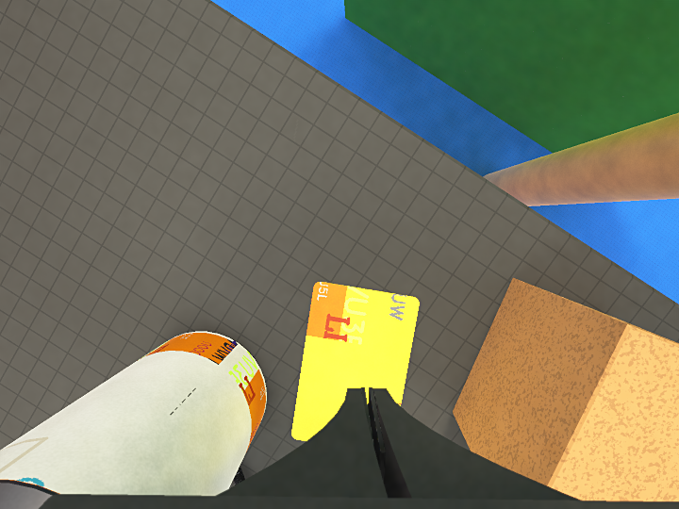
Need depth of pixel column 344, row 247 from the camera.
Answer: 196mm
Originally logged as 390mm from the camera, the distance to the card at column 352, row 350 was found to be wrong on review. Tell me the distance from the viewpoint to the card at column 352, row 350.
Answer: 200mm
